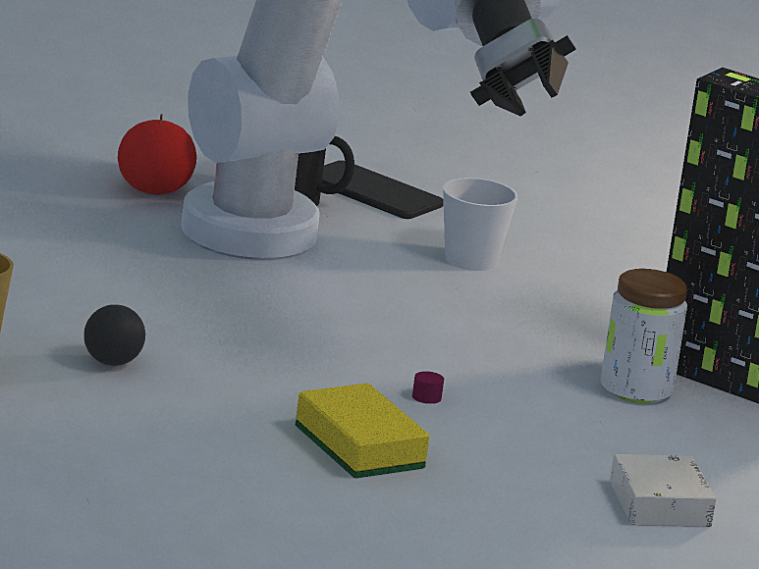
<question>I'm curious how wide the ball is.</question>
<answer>Roughly 0.06 m</answer>
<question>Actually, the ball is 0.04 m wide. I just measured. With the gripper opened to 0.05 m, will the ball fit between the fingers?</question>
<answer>Yep</answer>
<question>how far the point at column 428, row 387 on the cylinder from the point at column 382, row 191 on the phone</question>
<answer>Roughly 0.37 m</answer>
